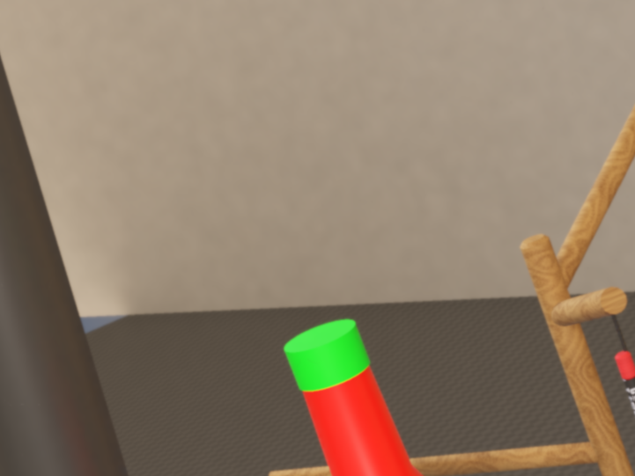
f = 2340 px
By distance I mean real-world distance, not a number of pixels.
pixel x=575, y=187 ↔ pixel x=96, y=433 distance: 3359 millimeters
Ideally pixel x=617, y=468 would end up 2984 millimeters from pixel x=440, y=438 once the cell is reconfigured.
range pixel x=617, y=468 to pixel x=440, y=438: 2799 millimeters
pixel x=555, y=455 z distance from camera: 1161 millimeters
